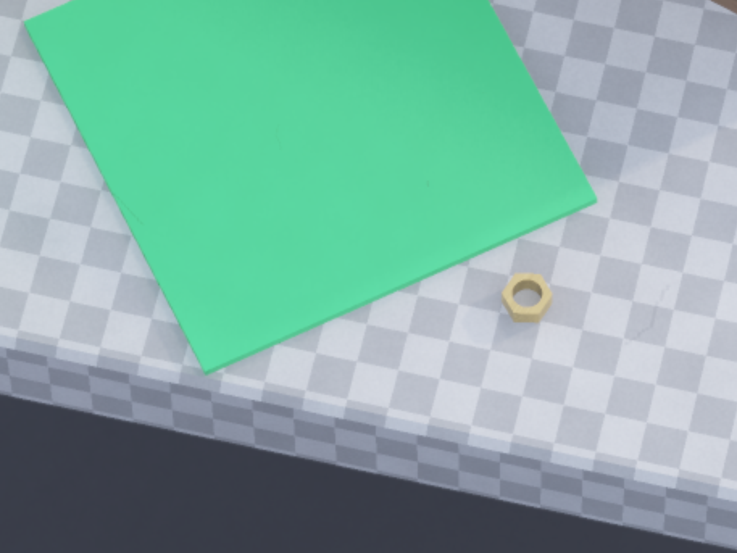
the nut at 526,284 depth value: 157 centimetres.
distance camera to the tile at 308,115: 158 centimetres.
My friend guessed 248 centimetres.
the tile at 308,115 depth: 158 centimetres.
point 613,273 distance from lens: 157 centimetres.
